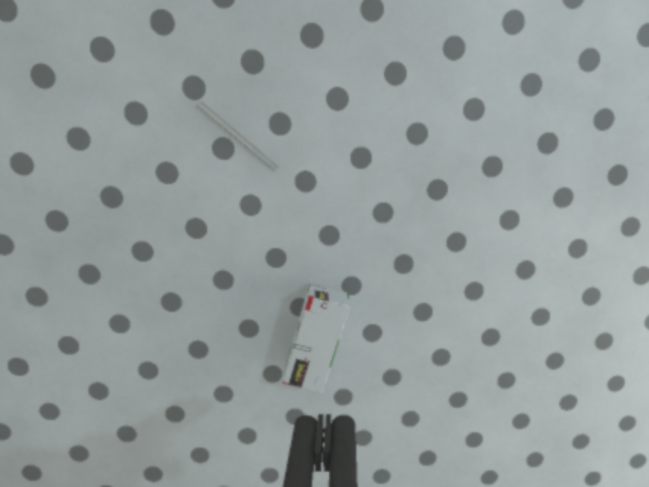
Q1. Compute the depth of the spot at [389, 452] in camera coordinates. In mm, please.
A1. 300

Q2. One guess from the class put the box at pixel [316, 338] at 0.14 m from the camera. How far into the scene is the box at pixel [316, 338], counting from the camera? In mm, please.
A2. 251

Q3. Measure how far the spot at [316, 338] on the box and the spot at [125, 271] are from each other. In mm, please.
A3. 129

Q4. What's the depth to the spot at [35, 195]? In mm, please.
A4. 253

